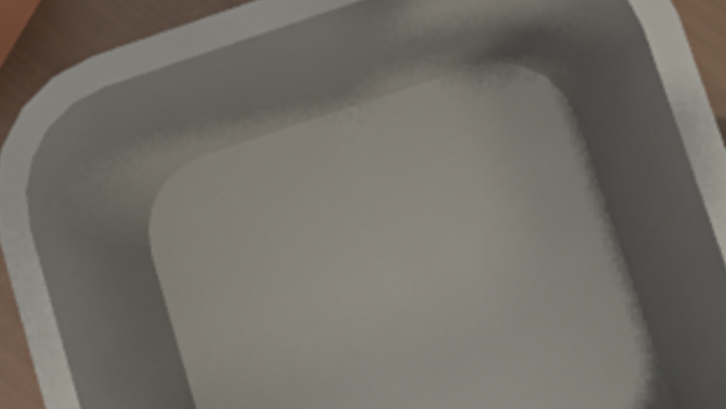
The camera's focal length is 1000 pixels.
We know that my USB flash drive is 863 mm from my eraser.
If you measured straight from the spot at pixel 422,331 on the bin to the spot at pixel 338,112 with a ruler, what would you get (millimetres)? 63 mm
